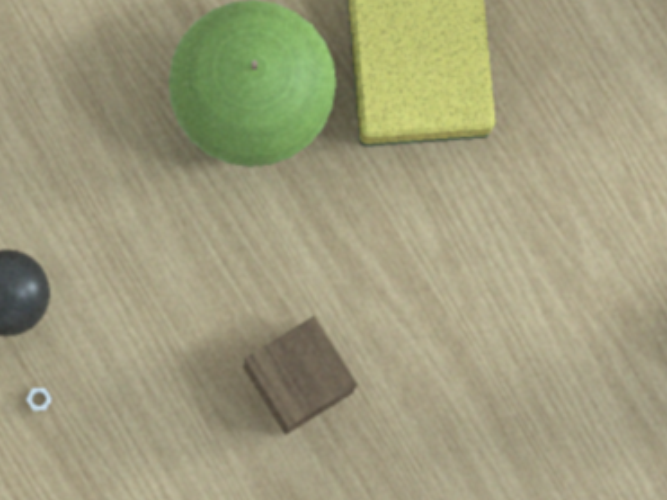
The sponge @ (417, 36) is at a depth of 1.69m.
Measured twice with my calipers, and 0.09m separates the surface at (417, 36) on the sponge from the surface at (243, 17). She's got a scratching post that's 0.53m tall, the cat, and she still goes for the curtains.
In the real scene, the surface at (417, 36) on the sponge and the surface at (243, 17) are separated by 0.09m, point to point.
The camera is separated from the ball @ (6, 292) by 1.67m.
